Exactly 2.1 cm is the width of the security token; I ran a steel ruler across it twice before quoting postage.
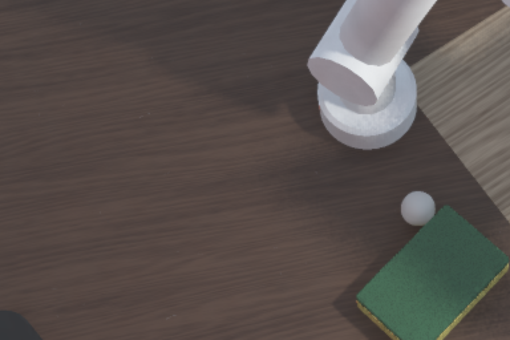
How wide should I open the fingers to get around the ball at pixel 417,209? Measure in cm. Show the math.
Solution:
Distance ≈ 122.5 cm
Edges: (401, 208), (434, 208)
Apparent size = 434 − 401 = 33 px
Focal length ≈ 1540 px
True size = distance × apparent size / focal length = 122.5 × 33 / 1540 = 2.6 cm
